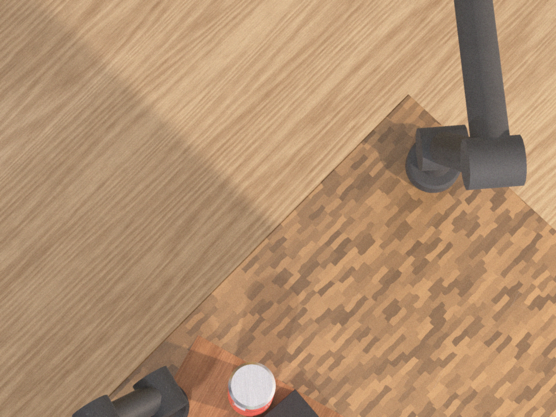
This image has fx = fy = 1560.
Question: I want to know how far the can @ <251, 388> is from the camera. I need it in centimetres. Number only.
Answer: 215

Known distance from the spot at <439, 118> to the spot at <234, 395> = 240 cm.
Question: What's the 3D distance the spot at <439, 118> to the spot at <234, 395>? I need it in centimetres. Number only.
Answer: 240

